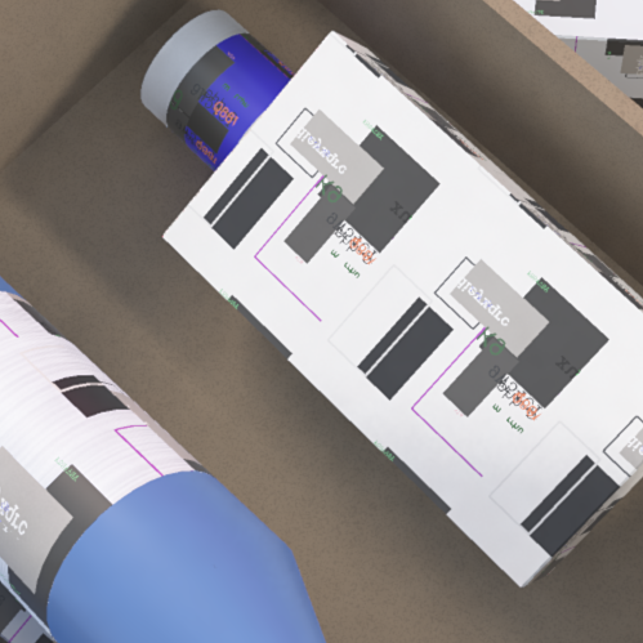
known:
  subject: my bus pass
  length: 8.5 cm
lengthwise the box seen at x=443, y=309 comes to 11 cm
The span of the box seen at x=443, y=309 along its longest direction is 11 cm.
